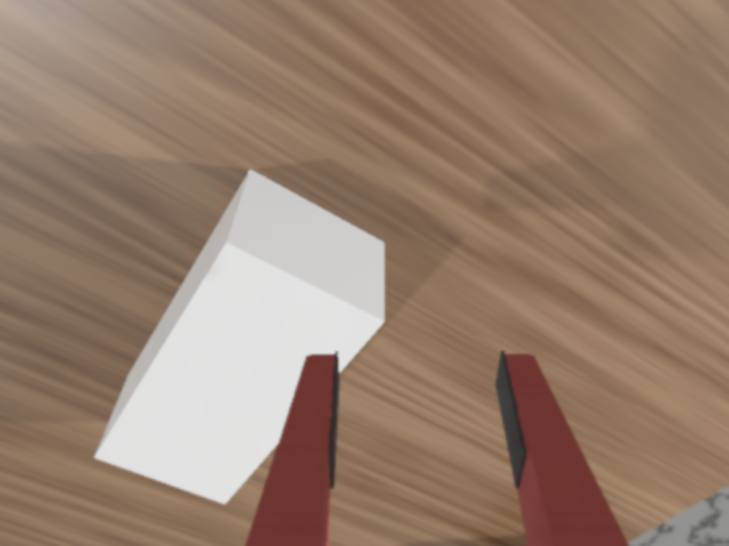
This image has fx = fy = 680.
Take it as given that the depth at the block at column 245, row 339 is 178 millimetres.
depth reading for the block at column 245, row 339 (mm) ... 178
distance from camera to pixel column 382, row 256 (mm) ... 195
